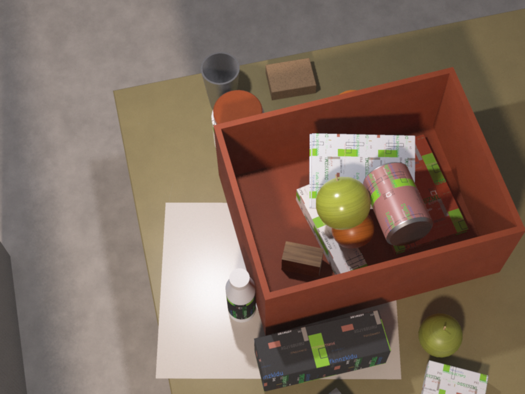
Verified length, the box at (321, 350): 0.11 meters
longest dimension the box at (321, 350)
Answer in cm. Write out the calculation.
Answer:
Actual size ≈ 11.0 cm, as given
Answer: 11.0 cm
